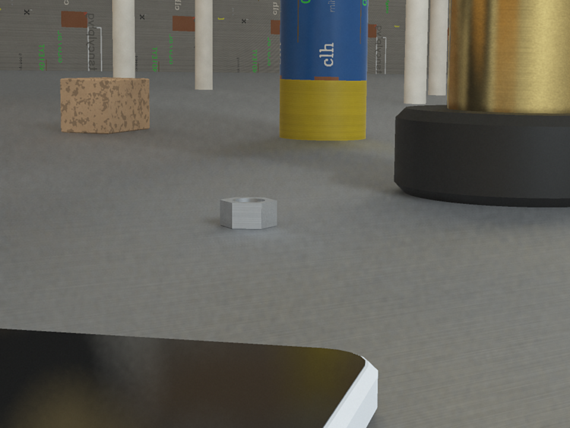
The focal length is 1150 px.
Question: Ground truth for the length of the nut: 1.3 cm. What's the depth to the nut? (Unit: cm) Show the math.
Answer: Actual span = 1.3 cm, as given
Opposite edges: (220, 213), (276, 213)
Span in the image = 276 - 220 = 56 px
Depth = focal length * actual span / span in the image = 1150 * 1.3 / 56 = 26.7 cm
